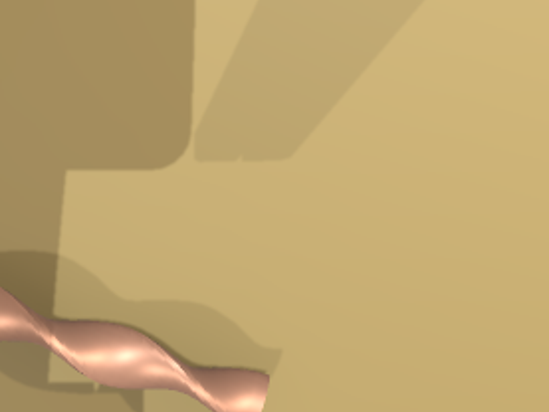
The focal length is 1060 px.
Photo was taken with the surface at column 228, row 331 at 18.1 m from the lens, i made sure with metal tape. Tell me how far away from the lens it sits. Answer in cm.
Roughly 18.1cm. The 18.1 m figure must have the wrong number or unit.

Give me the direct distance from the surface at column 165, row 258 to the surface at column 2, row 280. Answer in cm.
2.7cm

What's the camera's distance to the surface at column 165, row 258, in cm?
17.5cm

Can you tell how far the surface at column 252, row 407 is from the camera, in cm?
17.8cm

